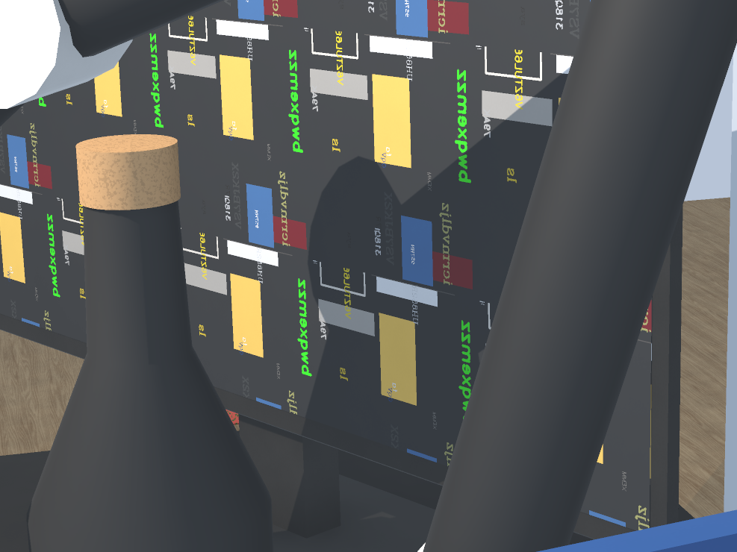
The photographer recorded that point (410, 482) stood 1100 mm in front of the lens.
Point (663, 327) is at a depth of 765 mm.
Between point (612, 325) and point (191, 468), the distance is 164 mm.
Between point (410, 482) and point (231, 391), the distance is 153 mm.
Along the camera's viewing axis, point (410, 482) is 1100 mm out.
